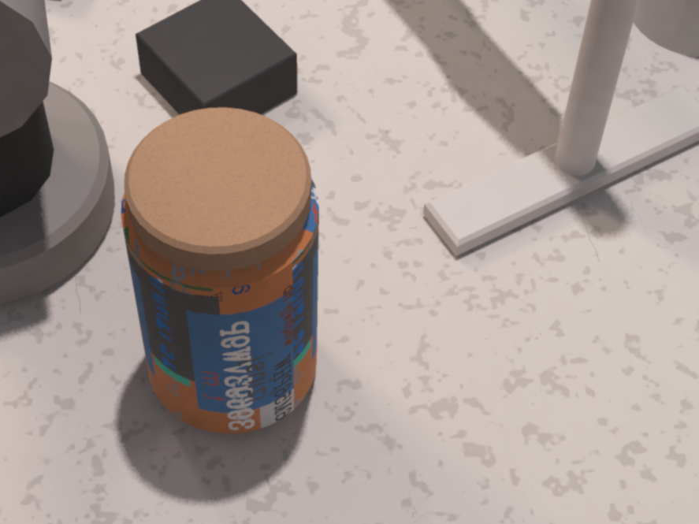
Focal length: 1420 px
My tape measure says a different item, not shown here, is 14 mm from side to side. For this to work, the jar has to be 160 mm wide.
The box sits 726 mm from the camera.
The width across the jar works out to 75 mm.
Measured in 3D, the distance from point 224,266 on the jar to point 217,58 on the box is 224 mm.
